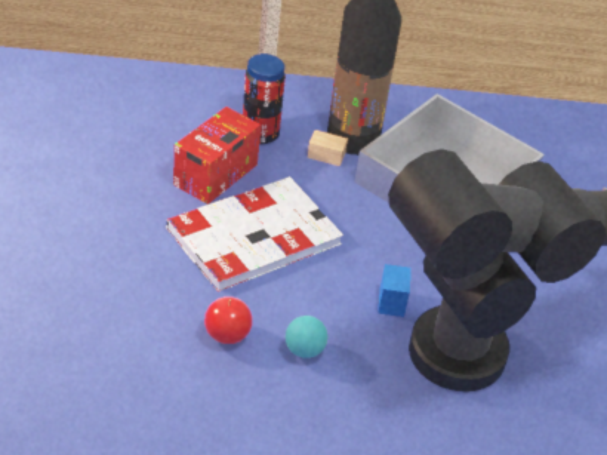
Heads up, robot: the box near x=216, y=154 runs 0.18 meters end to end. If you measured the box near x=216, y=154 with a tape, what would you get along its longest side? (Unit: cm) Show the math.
Actual size ≈ 18.0 cm (as stated)
No estimate is needed, so the answer is 18.0 cm.
